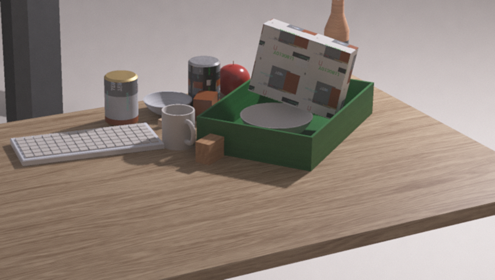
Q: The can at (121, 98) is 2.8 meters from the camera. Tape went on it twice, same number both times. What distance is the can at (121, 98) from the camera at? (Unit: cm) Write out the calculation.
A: Depth = 280.0 cm (from the question)
There's nothing to calculate: the depth is 280.0 cm.
